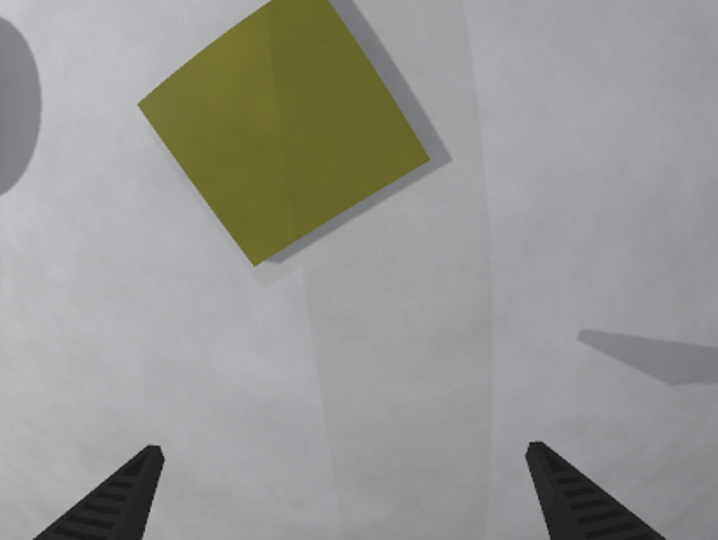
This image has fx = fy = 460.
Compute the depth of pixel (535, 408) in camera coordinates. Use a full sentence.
The depth of pixel (535, 408) is 242 mm.
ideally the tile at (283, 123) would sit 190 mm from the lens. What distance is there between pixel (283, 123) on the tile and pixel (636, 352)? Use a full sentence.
The Euclidean distance from pixel (283, 123) on the tile to pixel (636, 352) measures 221 mm.
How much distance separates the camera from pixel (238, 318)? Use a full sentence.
In camera coordinates, pixel (238, 318) has a depth of 219 mm.
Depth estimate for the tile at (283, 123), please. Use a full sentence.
The tile at (283, 123) has a depth from the camera of 174 mm.
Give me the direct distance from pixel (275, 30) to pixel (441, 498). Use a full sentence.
The Euclidean distance from pixel (275, 30) to pixel (441, 498) measures 278 mm.
